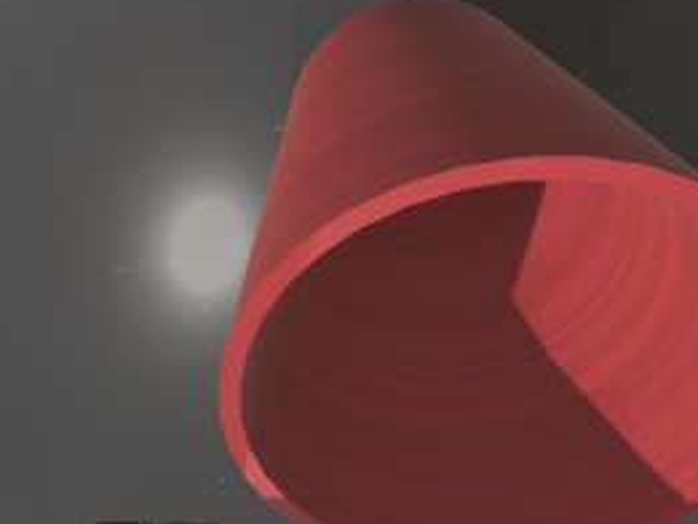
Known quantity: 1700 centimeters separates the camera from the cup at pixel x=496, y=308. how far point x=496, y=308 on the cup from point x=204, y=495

~14.3 centimeters.

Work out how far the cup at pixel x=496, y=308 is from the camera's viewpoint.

It looks closer to 17.6 centimeters, so I'd double-check that 1700 centimeters.

